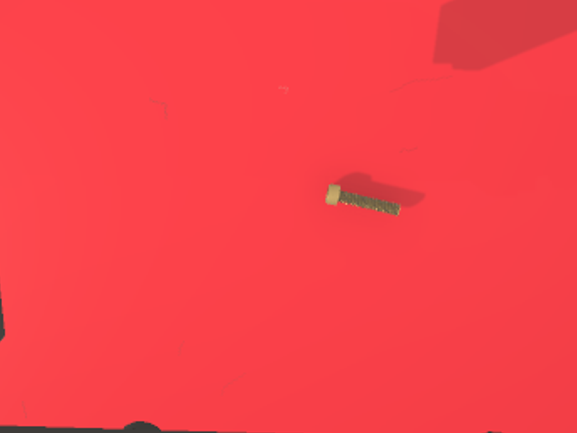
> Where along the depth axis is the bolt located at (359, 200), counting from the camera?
Around 16.8 centimeters.
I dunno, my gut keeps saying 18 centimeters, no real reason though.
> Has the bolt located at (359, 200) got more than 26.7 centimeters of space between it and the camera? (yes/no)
No.
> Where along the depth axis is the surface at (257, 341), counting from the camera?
Around 18.3 centimeters.
